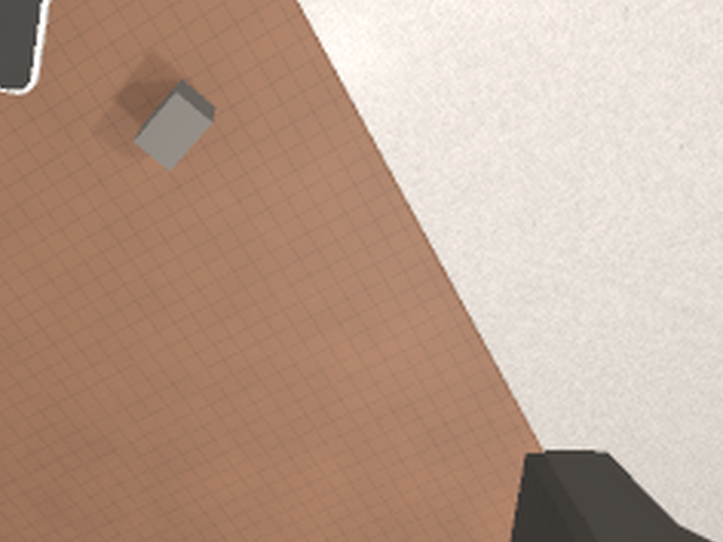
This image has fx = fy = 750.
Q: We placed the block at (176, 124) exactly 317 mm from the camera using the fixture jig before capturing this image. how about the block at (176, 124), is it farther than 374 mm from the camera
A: No.
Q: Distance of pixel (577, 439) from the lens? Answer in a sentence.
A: The scene depth at pixel (577, 439) is 1437 mm.
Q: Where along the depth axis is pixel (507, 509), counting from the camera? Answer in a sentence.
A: Measured from the camera, pixel (507, 509) is 475 mm away.
